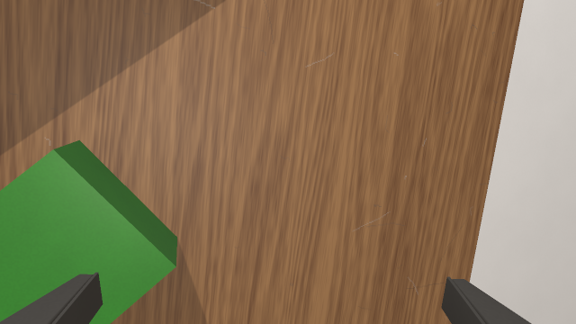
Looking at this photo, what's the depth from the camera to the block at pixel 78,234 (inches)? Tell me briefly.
Roughly 4.5 inches.
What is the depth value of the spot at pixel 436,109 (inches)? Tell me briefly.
Its depth is about 7 inches.
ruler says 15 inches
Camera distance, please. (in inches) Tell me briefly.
The stated value is 15 inches.
